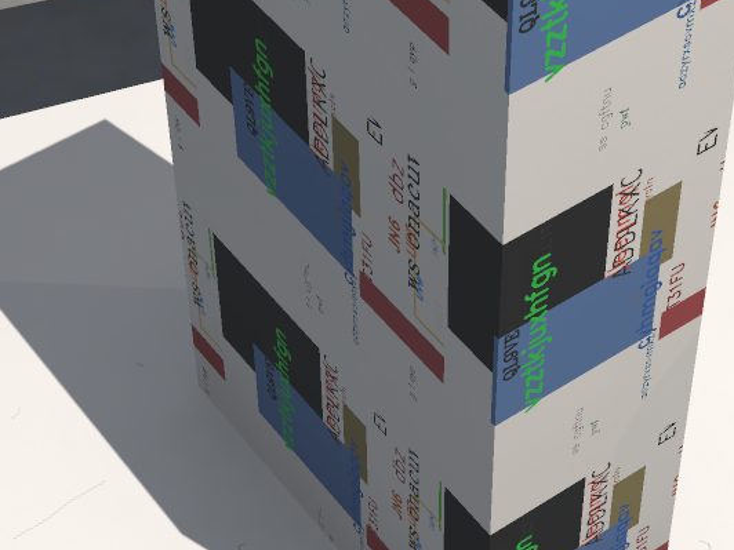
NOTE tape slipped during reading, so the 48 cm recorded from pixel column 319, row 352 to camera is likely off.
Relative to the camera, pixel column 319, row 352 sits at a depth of 35 cm.
